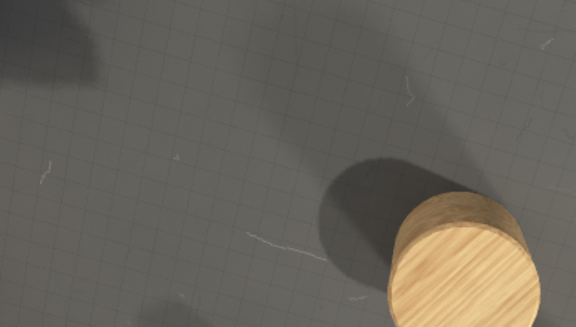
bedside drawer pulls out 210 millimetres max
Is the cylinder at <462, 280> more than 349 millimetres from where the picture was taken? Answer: no
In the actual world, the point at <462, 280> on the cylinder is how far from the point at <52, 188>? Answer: roughly 152 millimetres
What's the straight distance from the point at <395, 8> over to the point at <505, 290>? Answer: roughly 99 millimetres
